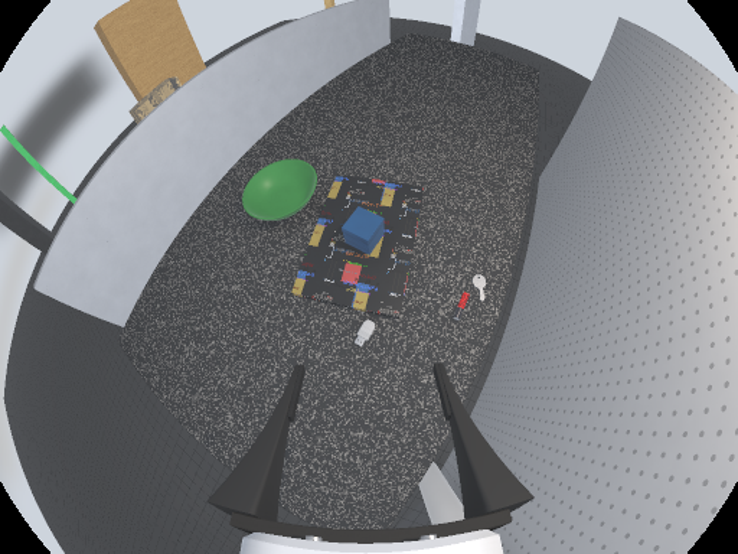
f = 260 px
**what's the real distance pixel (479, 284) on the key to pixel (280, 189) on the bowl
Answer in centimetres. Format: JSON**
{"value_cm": 41.5}

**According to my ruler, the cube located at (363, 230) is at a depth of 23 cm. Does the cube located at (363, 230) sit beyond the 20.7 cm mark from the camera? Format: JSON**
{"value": true}

